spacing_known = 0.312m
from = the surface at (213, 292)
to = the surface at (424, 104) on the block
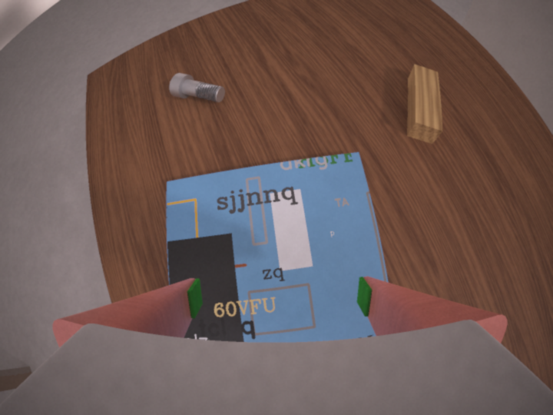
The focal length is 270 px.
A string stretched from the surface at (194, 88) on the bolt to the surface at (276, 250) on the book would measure 0.223m.
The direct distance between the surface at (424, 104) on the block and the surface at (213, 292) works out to 0.312m.
